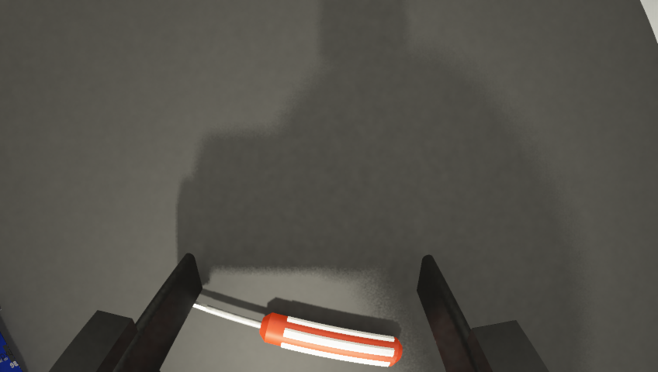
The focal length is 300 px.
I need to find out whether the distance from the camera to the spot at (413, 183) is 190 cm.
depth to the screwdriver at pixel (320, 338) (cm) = 10.9
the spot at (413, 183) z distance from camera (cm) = 12.7
